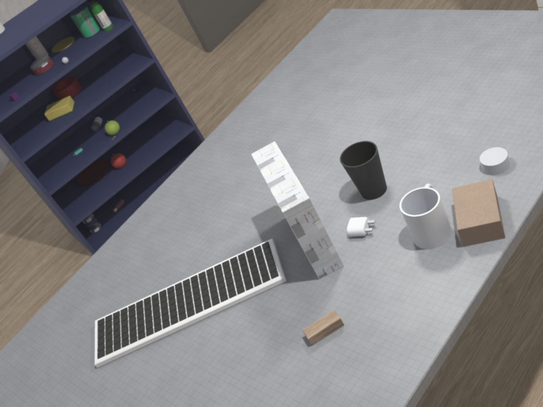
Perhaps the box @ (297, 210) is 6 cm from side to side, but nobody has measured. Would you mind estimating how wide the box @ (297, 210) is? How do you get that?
Distance ≈ 133.9 cm
Opposite edges: (284, 216), (311, 202)
Apparent size = √((311 - 284)² + (216 - 202)²) = 30 px
Focal length ≈ 730 px
Actual size = distance × apparent size / focal length = 133.9 × 30 / 730 = 5.5 cm
